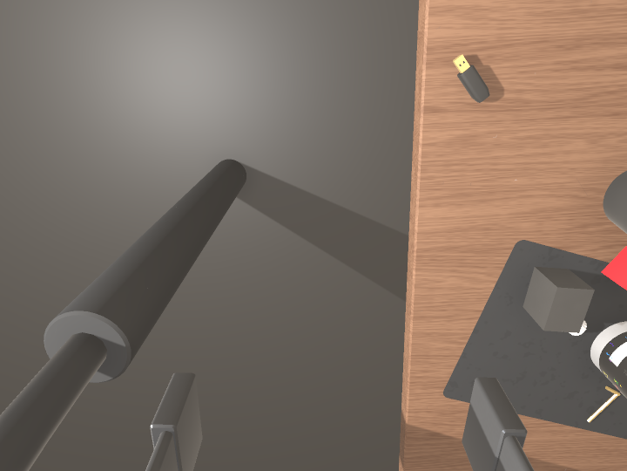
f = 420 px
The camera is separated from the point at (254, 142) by 112.5 cm.
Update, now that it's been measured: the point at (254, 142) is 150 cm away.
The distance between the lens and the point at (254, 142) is 150 cm.
